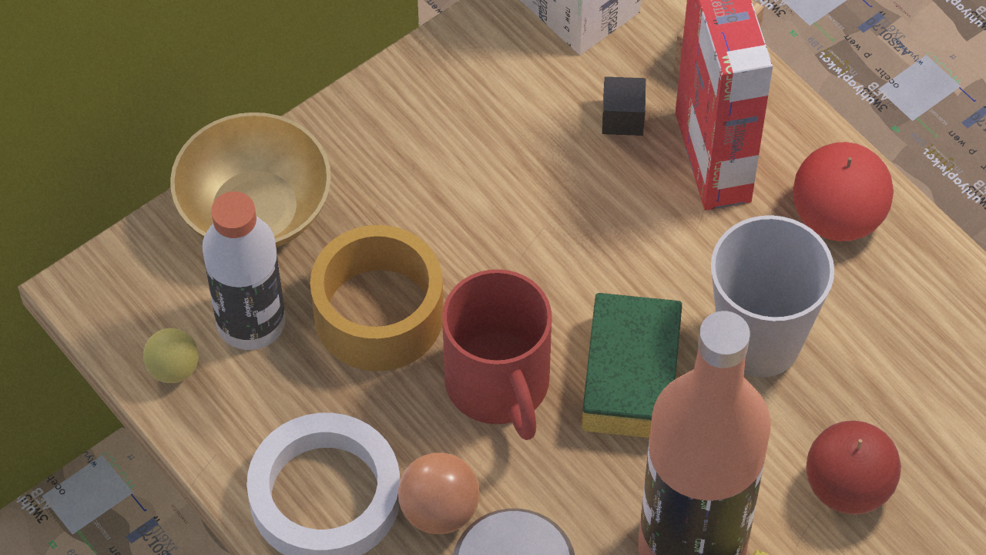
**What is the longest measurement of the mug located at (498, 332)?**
0.4 feet

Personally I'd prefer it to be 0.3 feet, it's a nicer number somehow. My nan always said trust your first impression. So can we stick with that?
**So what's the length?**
0.4 feet

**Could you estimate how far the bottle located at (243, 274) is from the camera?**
5.9 feet

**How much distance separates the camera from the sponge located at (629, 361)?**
6.1 feet

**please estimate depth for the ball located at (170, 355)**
6.1 feet

